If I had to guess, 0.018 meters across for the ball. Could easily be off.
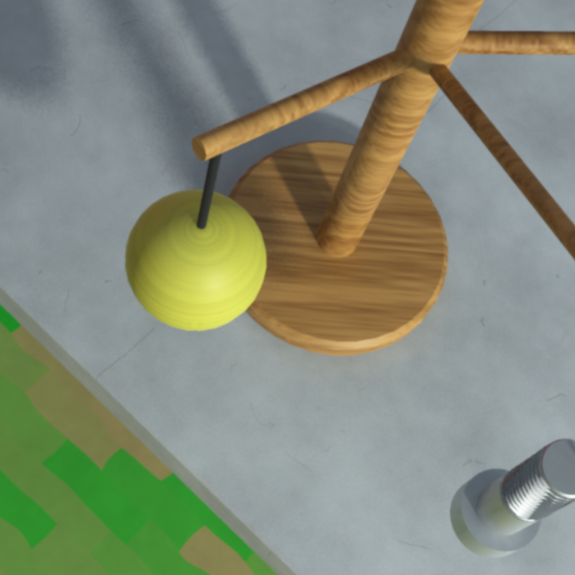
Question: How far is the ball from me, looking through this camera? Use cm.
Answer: 40.6 centimeters.

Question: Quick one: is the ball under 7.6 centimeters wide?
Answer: Yes.

